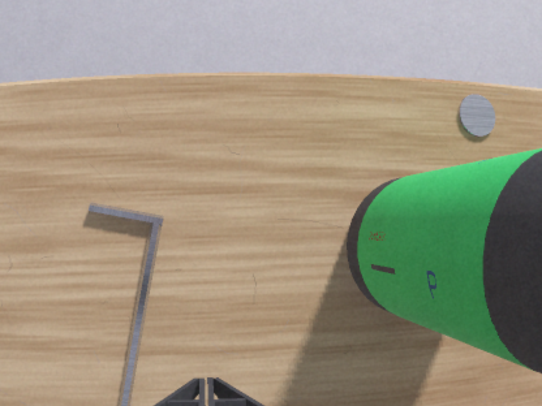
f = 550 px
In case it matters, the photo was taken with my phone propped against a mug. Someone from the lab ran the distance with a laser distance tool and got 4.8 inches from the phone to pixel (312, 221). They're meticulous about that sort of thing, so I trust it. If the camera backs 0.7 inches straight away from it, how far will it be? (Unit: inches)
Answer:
5.5 inches
